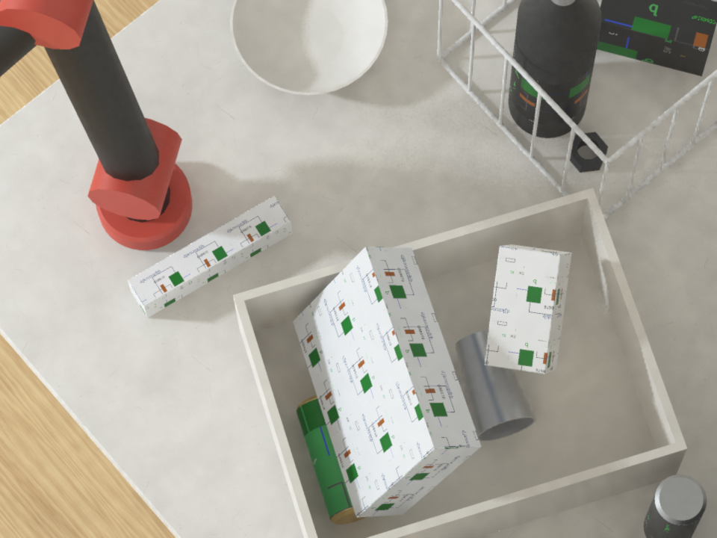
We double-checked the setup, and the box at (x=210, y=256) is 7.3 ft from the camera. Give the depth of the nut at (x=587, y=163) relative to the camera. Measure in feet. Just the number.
7.4
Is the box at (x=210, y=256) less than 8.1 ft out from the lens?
yes
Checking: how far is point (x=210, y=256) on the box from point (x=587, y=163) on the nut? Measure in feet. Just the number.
1.1
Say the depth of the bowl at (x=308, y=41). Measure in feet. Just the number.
7.6
